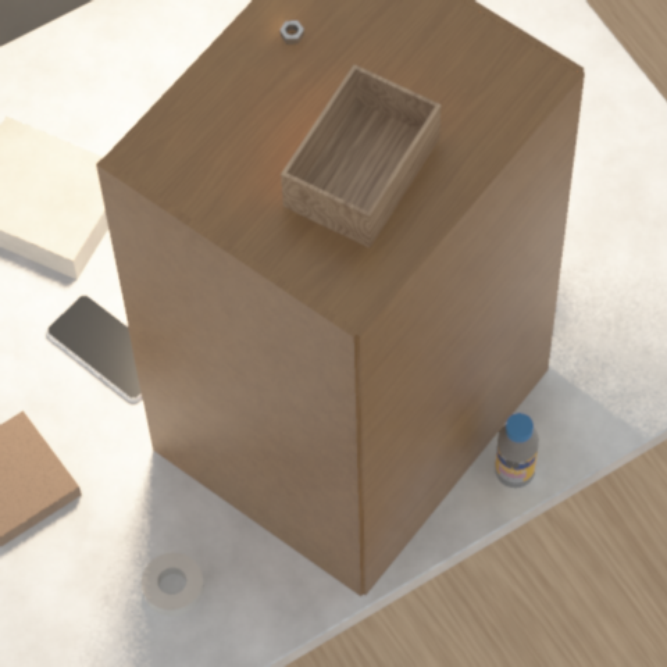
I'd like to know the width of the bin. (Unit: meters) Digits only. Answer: 0.1
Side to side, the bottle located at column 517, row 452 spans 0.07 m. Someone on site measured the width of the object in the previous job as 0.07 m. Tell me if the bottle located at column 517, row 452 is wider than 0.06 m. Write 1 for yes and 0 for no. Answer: 1
